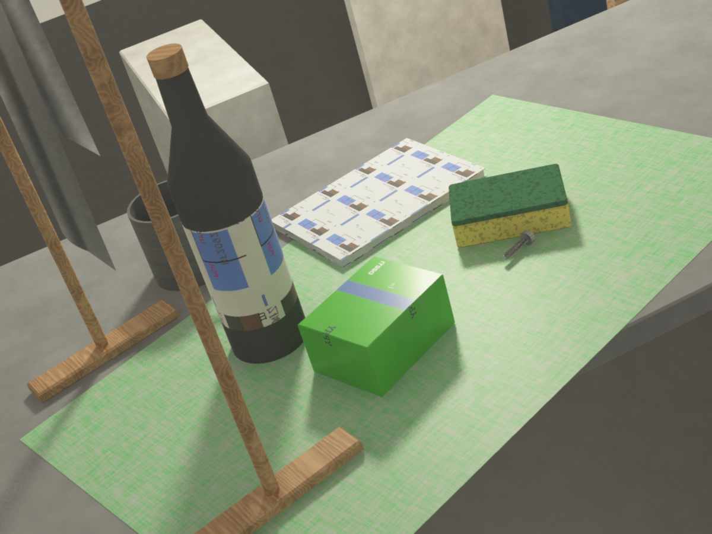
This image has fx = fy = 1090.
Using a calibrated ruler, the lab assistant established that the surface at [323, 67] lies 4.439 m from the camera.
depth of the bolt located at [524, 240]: 1.192 m.
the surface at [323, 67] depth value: 4.439 m.
